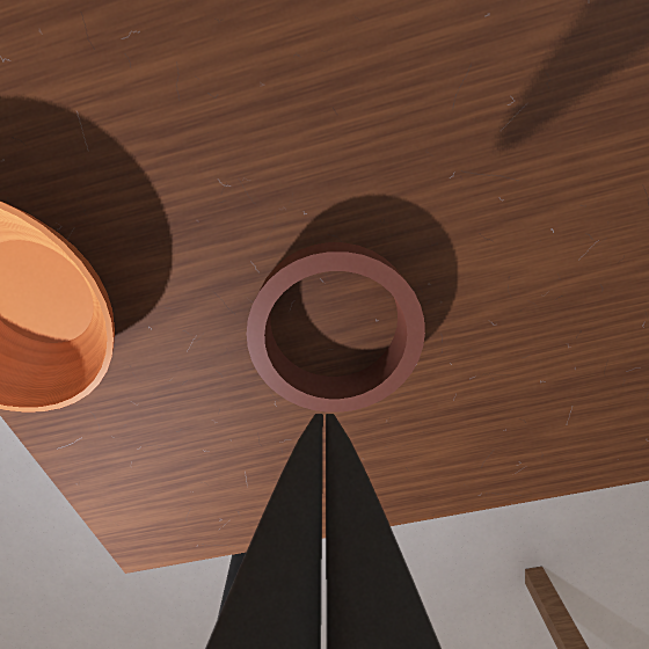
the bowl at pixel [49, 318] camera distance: 7.7 inches
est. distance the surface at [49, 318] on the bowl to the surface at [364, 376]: 7.4 inches
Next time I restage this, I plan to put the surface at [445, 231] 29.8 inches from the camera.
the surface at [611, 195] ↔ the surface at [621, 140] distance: 1 inch
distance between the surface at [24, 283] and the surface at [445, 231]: 9.1 inches
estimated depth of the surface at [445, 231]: 7.2 inches
